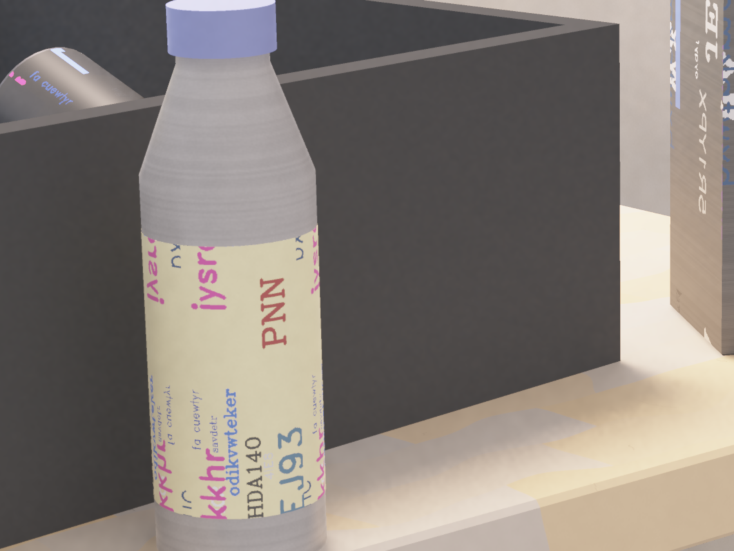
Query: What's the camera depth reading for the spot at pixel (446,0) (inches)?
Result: The camera is separated from the spot at pixel (446,0) by 55 in.
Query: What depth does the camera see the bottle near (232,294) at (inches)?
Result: The camera is separated from the bottle near (232,294) by 28 in.
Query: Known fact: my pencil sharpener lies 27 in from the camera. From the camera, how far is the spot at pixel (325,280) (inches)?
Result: The distance between the lens and the spot at pixel (325,280) is 33 in.
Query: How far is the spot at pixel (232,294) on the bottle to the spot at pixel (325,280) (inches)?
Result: A straight line from the spot at pixel (232,294) on the bottle to the spot at pixel (325,280) would be 5 in long.
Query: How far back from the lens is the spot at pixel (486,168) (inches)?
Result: The distance between the lens and the spot at pixel (486,168) is 35 in.
